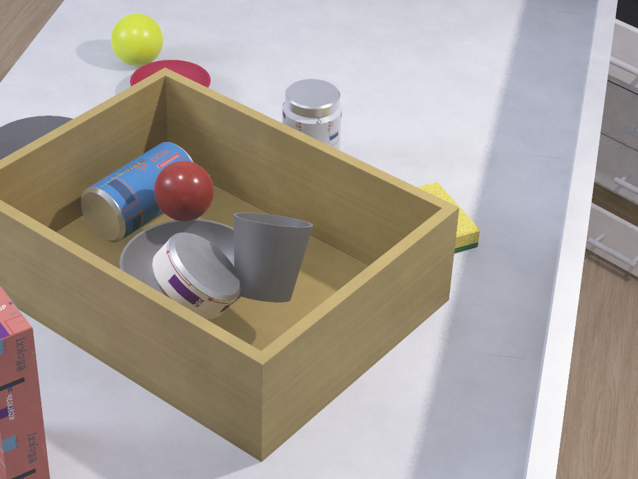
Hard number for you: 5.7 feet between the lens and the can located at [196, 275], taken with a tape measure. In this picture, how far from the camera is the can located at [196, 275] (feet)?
5.7 feet

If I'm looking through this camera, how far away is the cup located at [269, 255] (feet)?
about 5.9 feet

